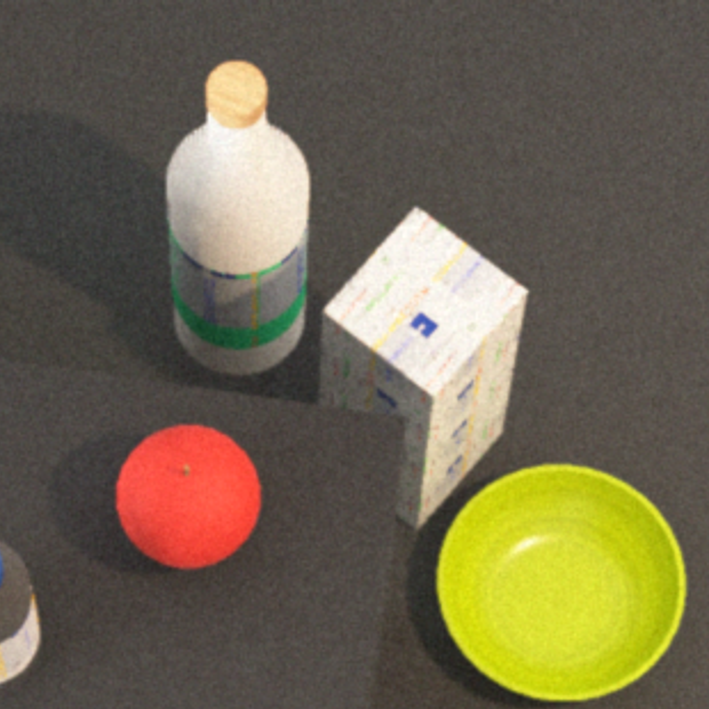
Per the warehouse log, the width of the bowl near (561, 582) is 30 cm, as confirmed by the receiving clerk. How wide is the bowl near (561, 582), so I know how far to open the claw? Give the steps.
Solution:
Physical size ~ 30.0 cm (given)
Answer: 30.0 cm
